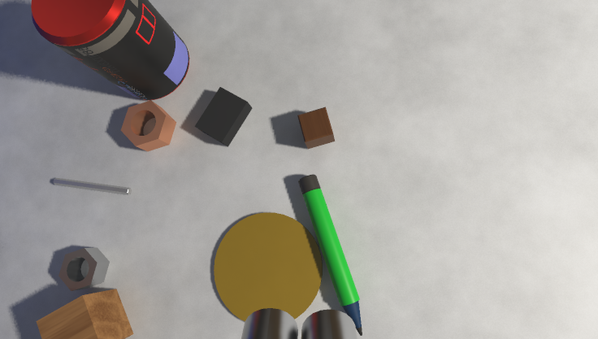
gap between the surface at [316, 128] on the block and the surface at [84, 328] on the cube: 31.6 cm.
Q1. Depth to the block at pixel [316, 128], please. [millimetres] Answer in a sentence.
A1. The z-distance from the camera to the block at pixel [316, 128] is 408 millimeters.

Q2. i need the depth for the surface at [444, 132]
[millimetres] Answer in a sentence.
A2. Seen from the camera, the surface at [444, 132] lies at a depth of 419 millimeters.

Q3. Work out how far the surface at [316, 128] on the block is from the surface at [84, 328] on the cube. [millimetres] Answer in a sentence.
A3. Taking depth into account, the surface at [316, 128] on the block and the surface at [84, 328] on the cube are 316 millimeters apart.

